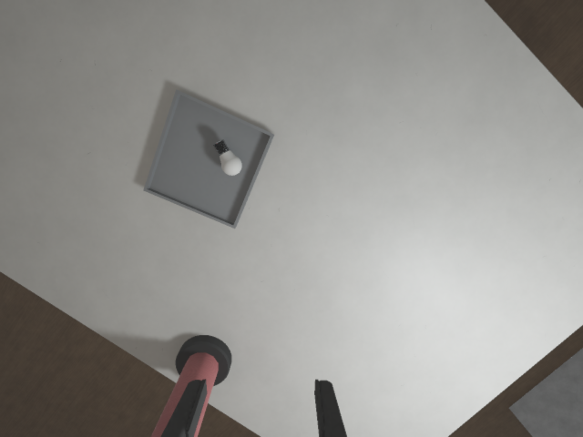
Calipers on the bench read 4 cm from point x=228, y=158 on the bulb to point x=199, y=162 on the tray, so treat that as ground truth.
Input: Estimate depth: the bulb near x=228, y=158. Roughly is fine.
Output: 29 cm.
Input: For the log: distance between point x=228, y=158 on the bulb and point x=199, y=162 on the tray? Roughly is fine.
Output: 4 cm.
